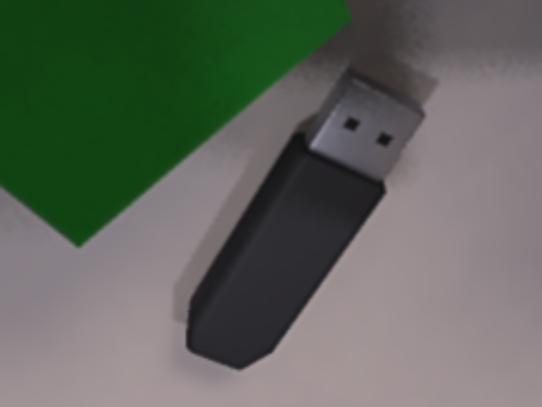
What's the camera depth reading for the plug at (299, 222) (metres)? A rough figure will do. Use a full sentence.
The camera is separated from the plug at (299, 222) by 0.13 meters.
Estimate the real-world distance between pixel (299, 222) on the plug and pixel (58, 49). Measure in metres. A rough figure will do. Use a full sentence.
The vector from pixel (299, 222) on the plug to pixel (58, 49) has a length of 0.05 meters.
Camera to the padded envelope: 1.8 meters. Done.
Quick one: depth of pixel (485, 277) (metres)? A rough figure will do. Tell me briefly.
Pixel (485, 277) has a depth from the camera of 0.15 meters.
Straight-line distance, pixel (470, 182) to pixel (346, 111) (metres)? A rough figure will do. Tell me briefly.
As the crow flies, pixel (470, 182) to pixel (346, 111) is 0.03 meters.
